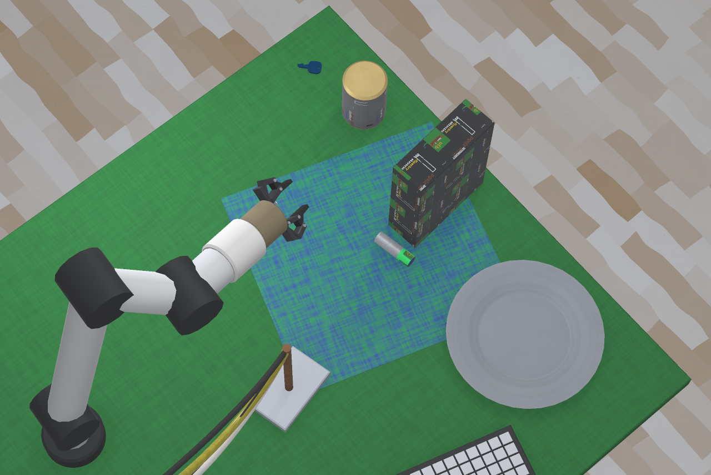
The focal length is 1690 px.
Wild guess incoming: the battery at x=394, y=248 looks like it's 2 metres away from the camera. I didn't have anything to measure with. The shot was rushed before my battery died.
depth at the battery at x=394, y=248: 2.74 metres
